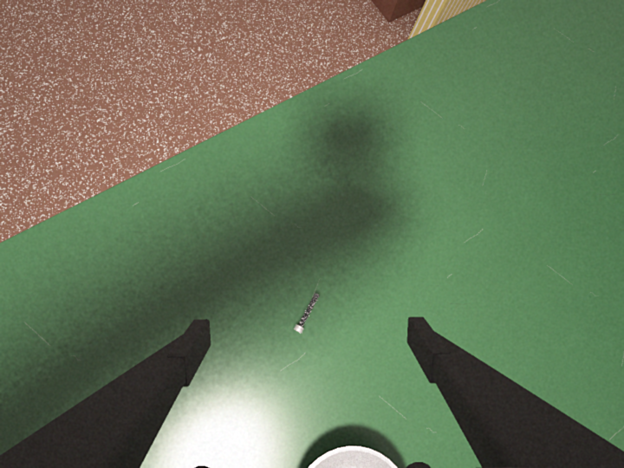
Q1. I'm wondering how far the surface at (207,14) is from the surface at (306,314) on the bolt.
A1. Looks like 1.4 meters.

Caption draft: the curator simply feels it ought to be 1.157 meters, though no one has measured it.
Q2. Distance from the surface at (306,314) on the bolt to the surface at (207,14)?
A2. Estimated: 1.4 meters.

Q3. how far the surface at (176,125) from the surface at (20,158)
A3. 0.487 meters

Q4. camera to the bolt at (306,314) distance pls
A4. It's about 0.358 meters away.

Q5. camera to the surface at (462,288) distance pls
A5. The surface at (462,288) sits about 0.389 meters away.

